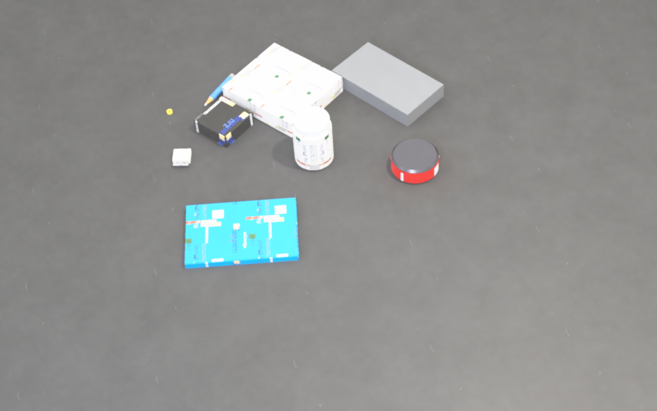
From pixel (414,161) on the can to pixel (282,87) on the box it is 31 cm.
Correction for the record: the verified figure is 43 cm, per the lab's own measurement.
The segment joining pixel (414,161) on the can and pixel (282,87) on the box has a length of 43 cm.
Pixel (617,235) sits 286 cm from the camera.
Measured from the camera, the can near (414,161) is 298 cm away.
